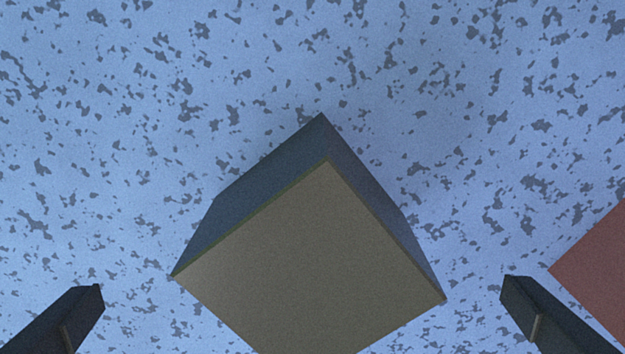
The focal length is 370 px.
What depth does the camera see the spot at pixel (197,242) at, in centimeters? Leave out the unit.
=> 11.6
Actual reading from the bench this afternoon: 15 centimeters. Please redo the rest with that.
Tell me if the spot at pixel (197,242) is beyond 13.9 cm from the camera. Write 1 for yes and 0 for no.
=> 1
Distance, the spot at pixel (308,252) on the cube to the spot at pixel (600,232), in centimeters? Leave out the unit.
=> 18
